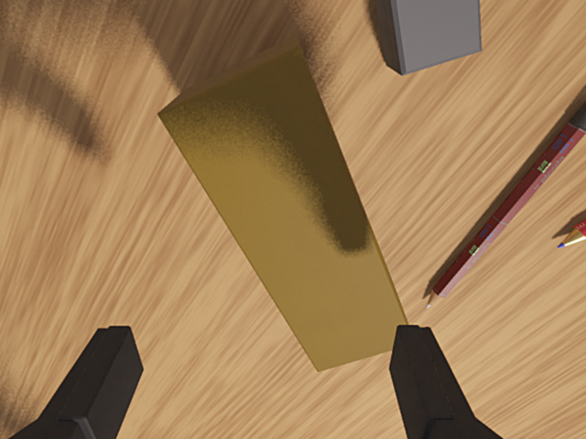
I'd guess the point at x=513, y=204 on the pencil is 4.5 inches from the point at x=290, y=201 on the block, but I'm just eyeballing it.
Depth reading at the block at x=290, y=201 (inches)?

6 inches.

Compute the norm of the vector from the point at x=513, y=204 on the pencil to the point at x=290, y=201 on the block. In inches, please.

It comes to 5 inches.

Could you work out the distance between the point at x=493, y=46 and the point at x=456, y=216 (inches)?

About 3.5 inches, straight-line.

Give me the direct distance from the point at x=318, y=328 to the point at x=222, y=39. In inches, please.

Looks like 5.6 inches.

